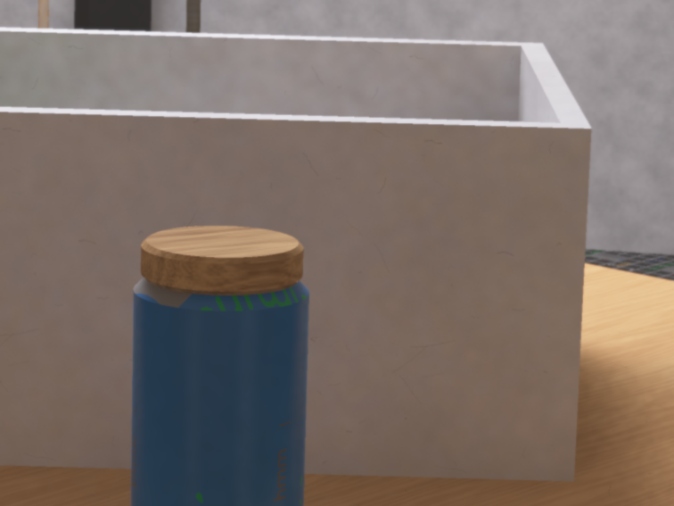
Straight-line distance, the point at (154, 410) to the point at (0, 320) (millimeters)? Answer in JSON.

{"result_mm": 221}

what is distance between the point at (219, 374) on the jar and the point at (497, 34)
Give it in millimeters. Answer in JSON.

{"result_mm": 3714}

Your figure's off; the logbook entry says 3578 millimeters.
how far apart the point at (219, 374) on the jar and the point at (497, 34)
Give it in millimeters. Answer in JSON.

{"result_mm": 3578}

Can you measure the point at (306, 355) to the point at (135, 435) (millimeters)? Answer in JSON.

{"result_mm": 72}

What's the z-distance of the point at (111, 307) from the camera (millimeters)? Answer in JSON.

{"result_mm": 1161}

